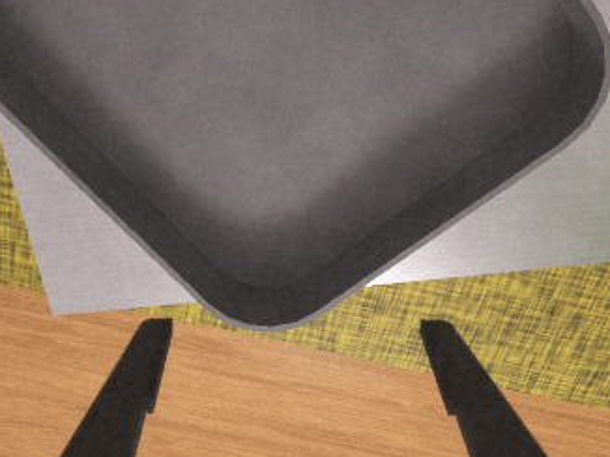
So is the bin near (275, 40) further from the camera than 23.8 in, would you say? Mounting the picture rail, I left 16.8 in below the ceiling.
No.
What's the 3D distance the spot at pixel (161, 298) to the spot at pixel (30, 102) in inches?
roughly 6.9 in
